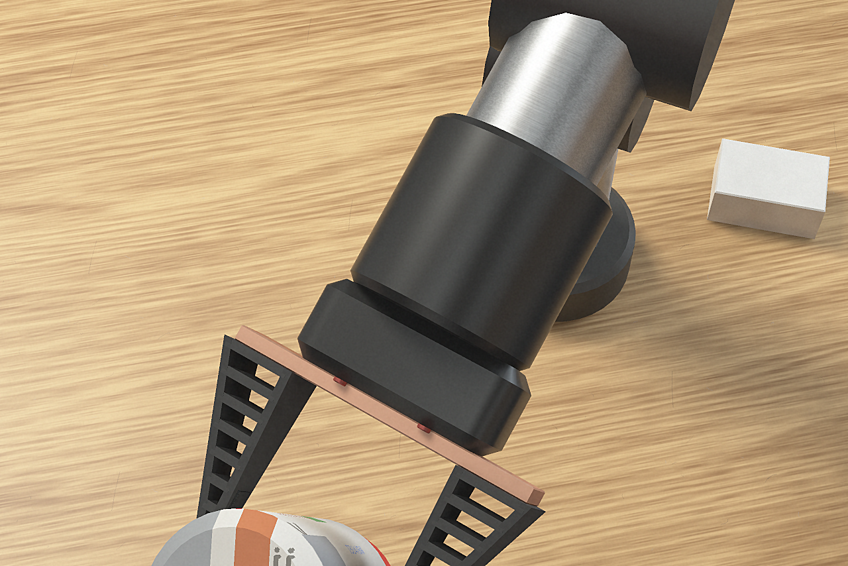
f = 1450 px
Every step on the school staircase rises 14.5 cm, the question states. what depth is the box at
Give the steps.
Actual span ≈ 6.5 cm
Edges: (713, 179), (825, 198)
Span in pixels = √((825 − 713)² + (198 − 179)²) = 114 px
Depth = focal length × actual span / span in pixels = 1450 × 6.5 / 114 = 82.7 cm
